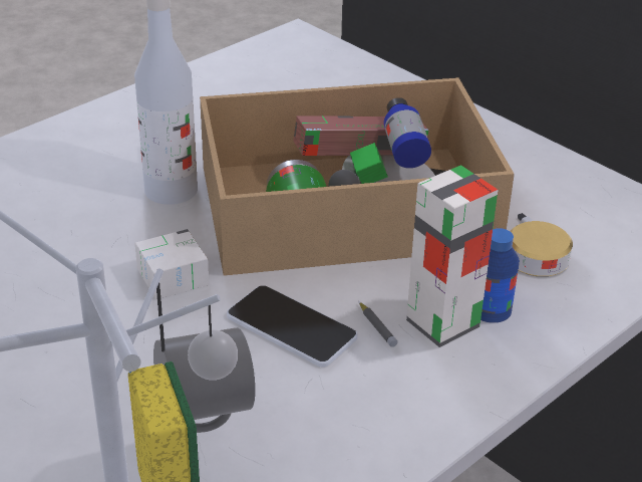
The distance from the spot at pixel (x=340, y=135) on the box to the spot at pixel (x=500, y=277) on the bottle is 1.1 feet.
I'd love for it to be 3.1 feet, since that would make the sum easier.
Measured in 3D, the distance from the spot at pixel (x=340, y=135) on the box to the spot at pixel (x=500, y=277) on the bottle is 1.1 feet.
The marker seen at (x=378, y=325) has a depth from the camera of 4.6 feet.
